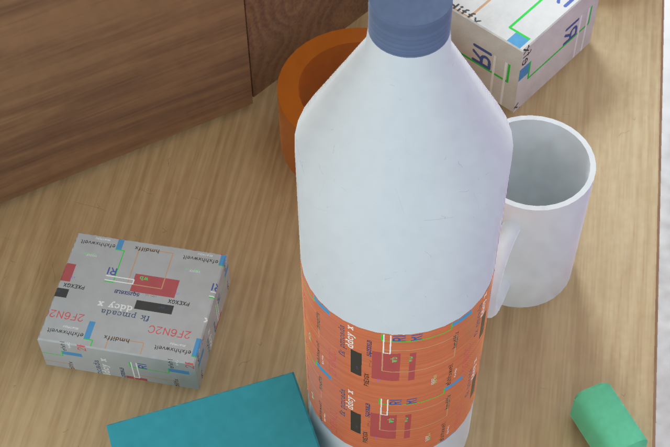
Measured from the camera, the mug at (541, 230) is 0.684 meters away.
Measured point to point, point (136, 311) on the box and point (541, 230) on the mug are 0.226 meters apart.
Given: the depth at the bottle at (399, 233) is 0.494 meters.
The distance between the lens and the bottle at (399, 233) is 0.494 meters.
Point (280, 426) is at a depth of 0.66 meters.
